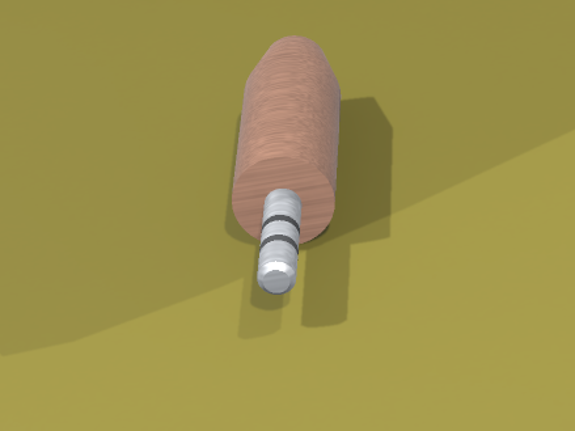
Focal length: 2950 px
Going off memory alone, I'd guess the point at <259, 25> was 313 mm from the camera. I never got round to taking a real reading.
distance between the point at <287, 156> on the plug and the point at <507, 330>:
29 mm
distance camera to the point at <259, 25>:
319 mm
